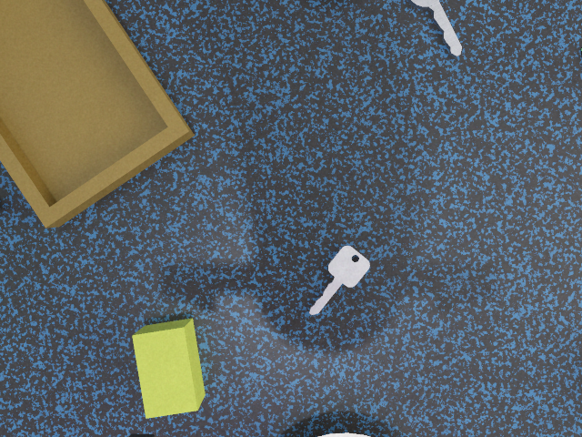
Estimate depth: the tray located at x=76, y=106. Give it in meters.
0.248
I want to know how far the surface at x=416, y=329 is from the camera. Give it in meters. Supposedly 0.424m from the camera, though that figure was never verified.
0.252
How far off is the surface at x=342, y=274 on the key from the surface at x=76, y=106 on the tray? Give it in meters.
0.17
